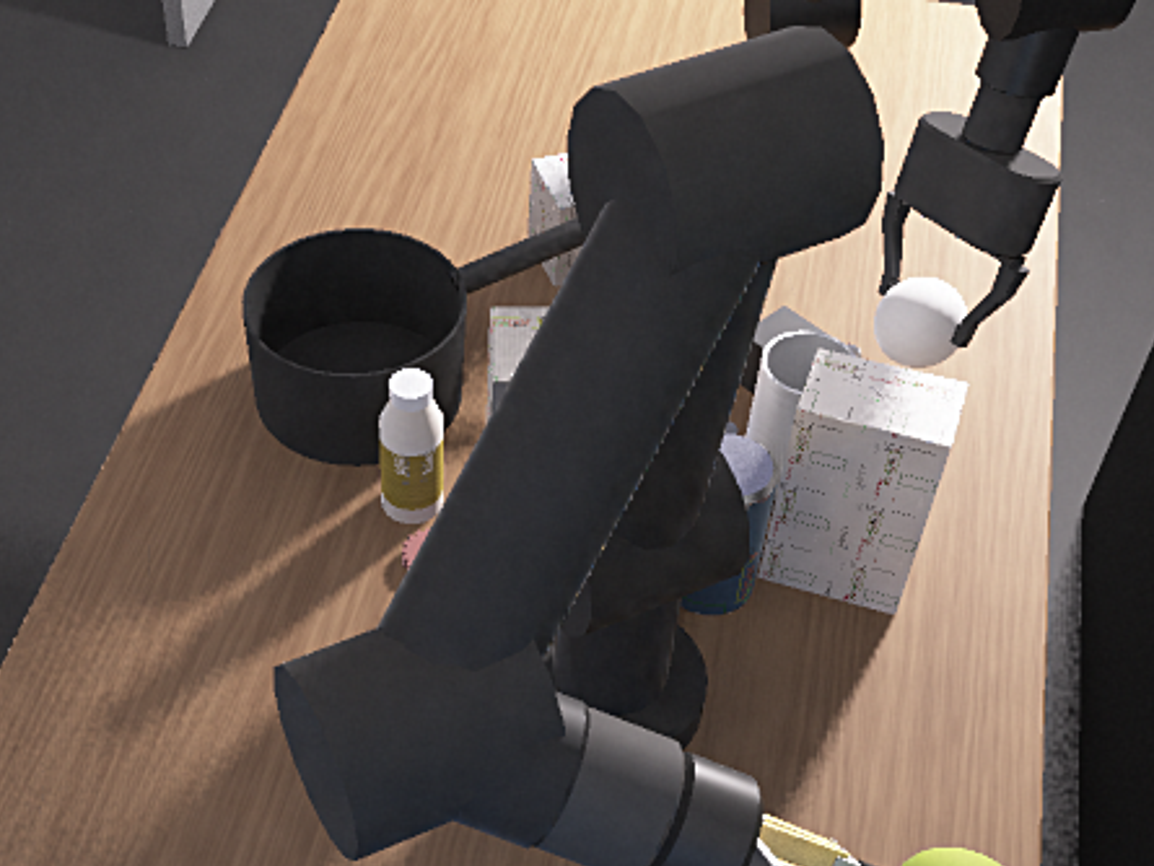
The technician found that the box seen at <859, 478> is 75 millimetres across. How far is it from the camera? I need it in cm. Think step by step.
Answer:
Physical span ≈ 7.5 cm (your figure)
Edges: (786, 460), (931, 499)
Apparent span = √((931 - 786)² + (499 - 460)²) = 150 px
Focal length ≈ 1700 px
Distance from the camera = focal length · physical span / apparent span = 1700 · 7.5 / 150 = 85.0 cm
